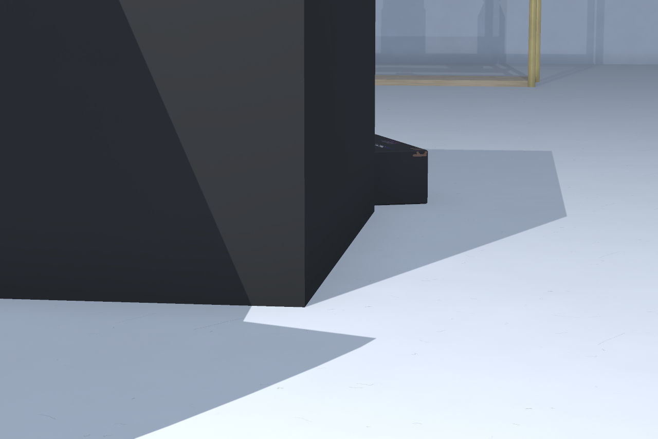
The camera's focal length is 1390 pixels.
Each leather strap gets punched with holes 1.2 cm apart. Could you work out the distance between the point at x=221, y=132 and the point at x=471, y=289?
14.1 cm
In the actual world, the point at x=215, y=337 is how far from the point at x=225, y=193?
7.9 cm
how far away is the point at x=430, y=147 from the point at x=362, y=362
82.8 cm
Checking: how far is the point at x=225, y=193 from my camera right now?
60.8 cm
